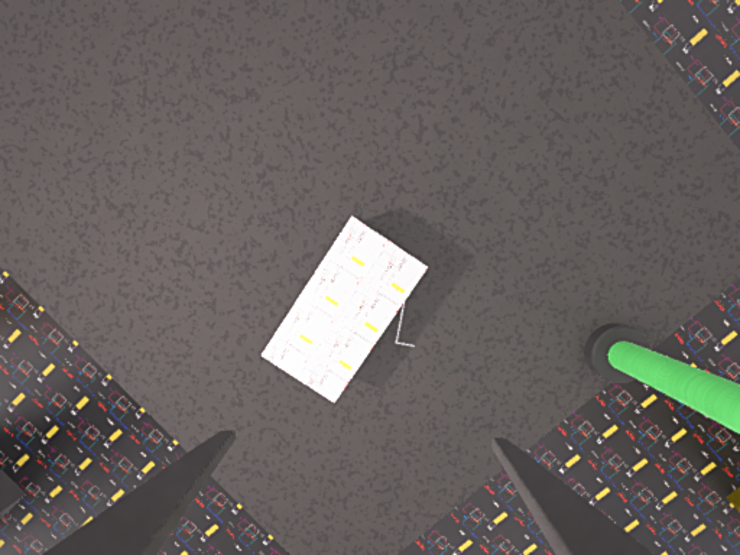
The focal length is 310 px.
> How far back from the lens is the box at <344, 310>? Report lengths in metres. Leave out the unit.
0.397
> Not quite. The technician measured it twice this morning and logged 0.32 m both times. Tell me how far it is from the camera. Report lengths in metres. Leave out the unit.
0.32
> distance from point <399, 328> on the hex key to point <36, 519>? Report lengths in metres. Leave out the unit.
1.819
